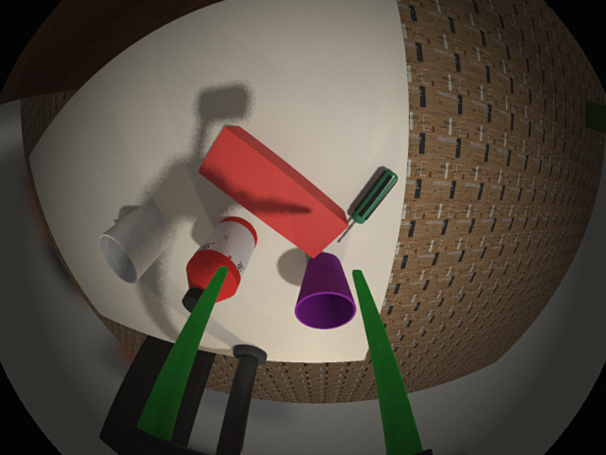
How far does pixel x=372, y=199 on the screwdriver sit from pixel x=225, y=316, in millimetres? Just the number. 366
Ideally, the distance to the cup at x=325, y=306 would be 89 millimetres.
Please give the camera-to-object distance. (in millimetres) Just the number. 272
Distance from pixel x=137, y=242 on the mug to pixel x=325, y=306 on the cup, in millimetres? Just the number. 279
